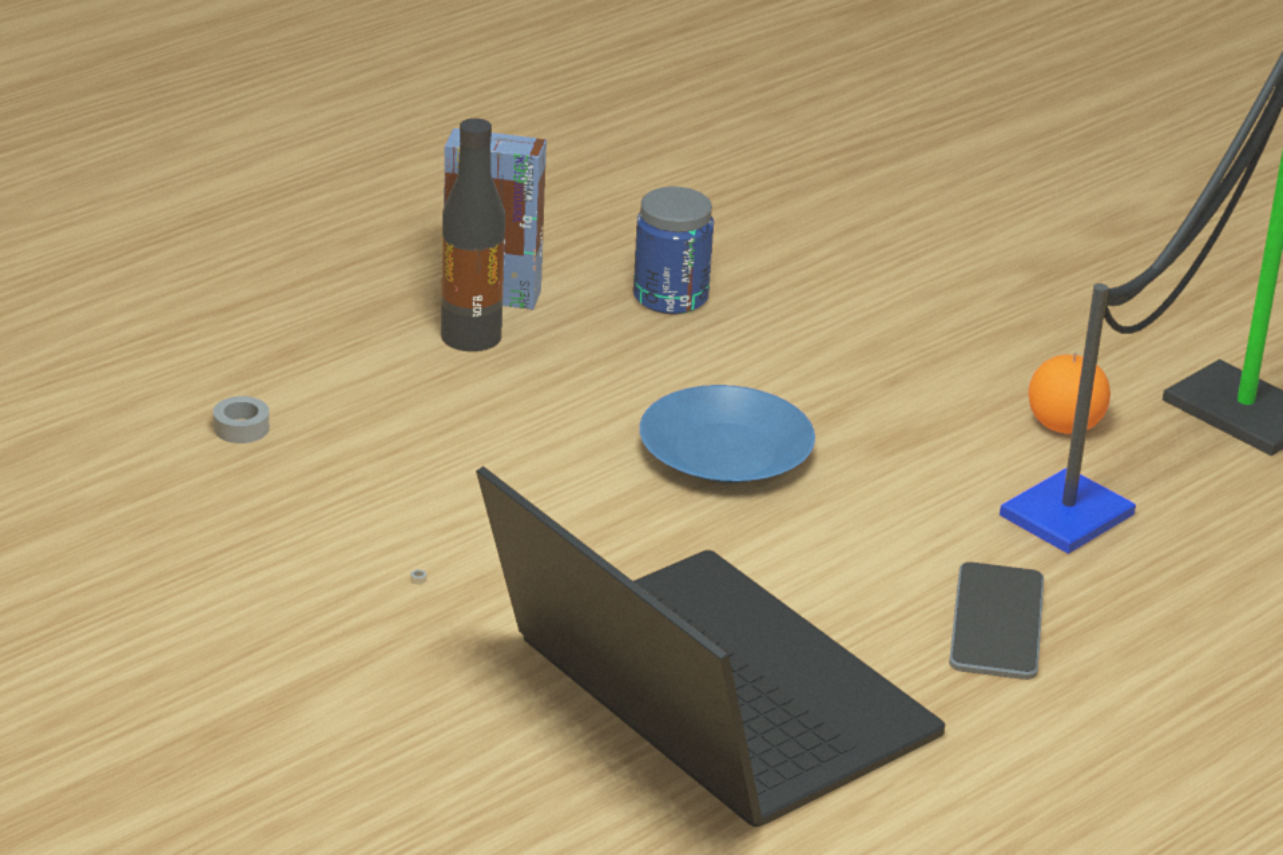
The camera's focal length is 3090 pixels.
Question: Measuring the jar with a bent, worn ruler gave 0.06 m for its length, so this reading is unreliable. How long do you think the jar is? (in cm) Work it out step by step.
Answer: Distance ~ 306.4 cm
Edges: (670, 313), (677, 188)
Apparent span = sqrt((677 - 670)**2 + (313 - 188)**2) = 125 px
Physical span = distance * apparent span / focal length = 306.4 * 125 / 3090 = 12.4 cm
